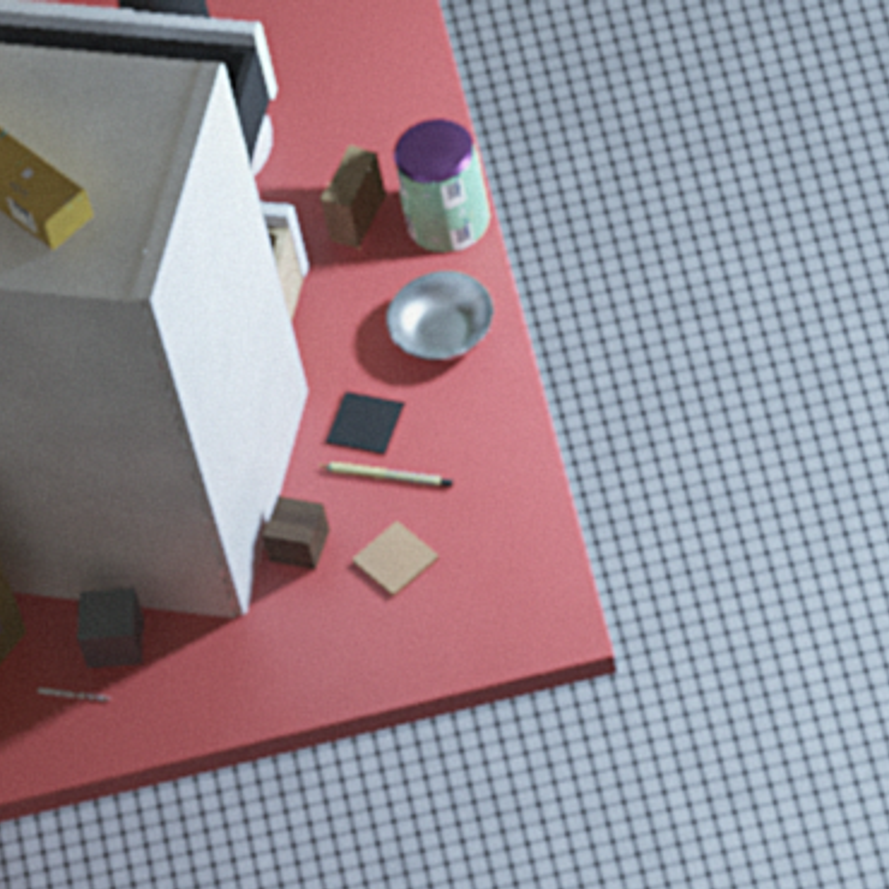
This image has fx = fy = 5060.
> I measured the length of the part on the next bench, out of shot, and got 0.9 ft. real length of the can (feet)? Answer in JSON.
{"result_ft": 0.4}
